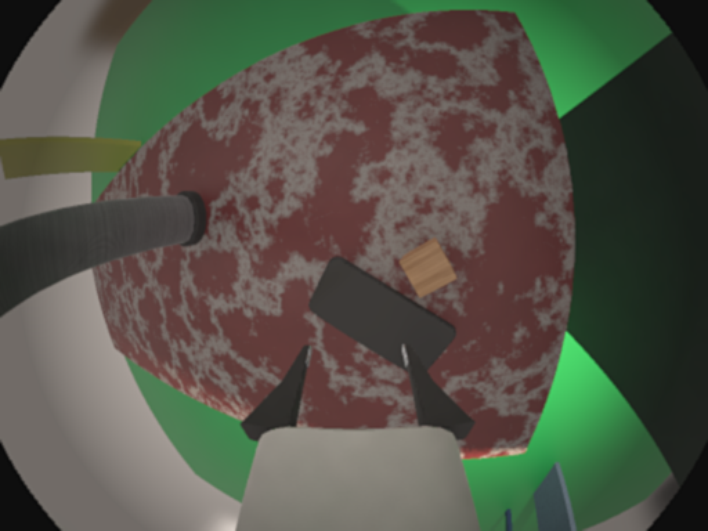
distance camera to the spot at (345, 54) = 0.215 m
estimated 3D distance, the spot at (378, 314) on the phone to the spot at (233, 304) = 0.223 m
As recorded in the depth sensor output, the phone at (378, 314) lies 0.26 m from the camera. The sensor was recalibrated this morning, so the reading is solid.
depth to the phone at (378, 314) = 0.26 m
